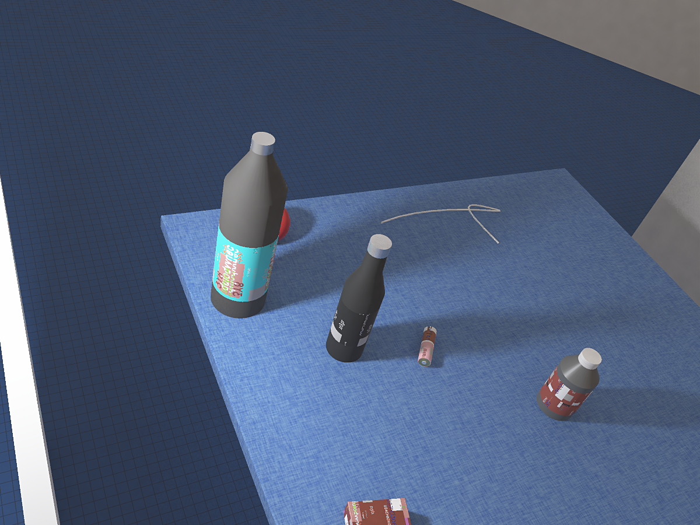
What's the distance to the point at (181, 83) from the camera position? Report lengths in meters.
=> about 2.66 m
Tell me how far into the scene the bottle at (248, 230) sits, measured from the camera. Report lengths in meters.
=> about 0.92 m
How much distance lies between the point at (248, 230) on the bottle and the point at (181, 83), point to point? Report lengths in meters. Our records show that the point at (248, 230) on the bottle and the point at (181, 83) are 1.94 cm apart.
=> I think there's been a mix-up: it looks like 1.94 m, not 1.94 cm.
